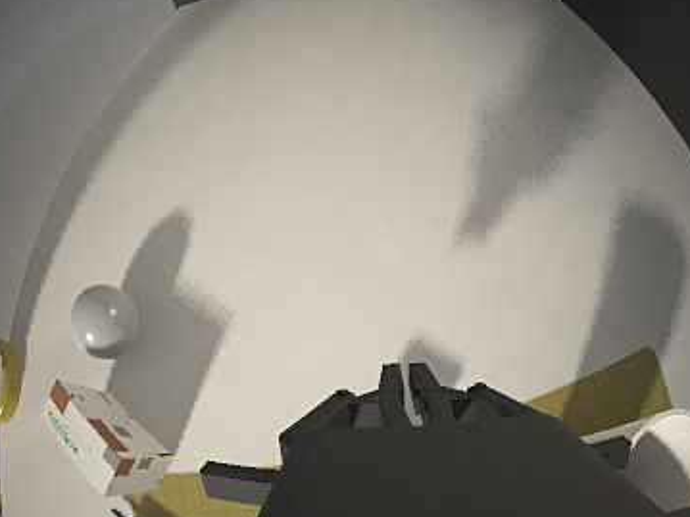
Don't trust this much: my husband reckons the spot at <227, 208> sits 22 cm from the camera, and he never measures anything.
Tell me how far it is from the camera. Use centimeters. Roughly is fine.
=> 29 cm
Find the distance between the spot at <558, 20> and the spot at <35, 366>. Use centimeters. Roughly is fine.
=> 90 cm
